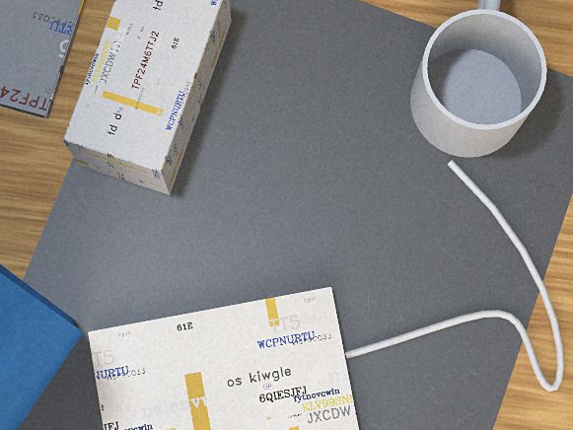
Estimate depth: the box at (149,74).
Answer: 856 millimeters.
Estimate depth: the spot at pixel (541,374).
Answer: 894 millimeters.
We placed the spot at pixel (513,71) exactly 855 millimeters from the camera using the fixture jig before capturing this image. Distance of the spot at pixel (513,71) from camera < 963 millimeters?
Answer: Yes.
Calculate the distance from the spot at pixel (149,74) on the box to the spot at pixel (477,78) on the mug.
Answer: 206 millimeters.
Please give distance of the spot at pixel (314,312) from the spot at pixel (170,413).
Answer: 102 millimeters.
